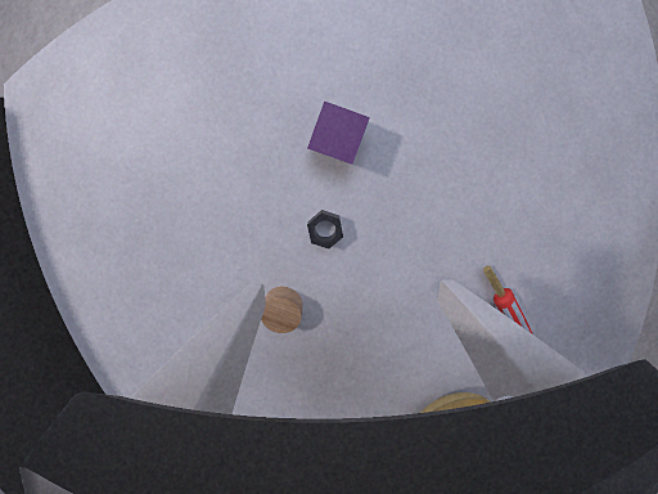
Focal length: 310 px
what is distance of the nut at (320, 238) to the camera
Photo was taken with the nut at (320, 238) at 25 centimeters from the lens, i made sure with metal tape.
25 centimeters
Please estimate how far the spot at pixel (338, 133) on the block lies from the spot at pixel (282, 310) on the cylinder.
14.8 centimeters
